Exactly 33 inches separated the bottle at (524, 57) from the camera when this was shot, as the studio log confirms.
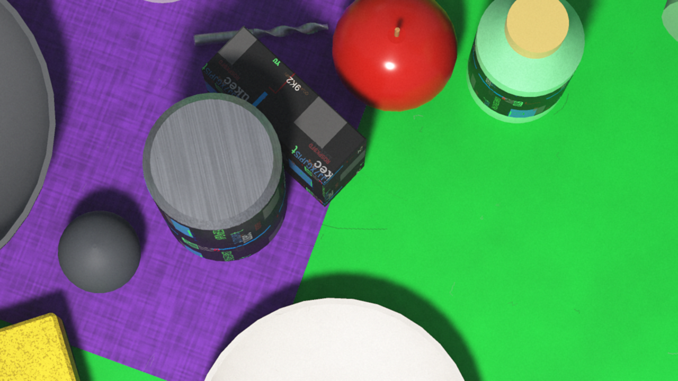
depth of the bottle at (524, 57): 33 inches.
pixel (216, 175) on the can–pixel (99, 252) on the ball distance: 3.6 inches.
